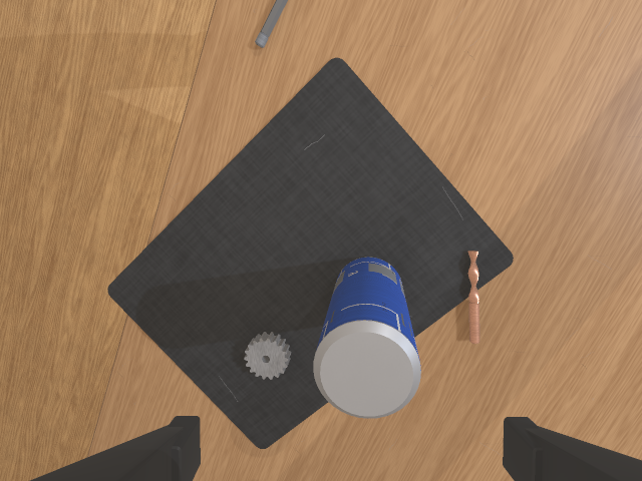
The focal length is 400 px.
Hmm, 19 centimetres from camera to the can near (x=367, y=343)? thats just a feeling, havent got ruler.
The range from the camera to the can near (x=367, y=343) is 18.9 centimetres.
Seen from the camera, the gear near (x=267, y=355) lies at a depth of 33.2 centimetres.
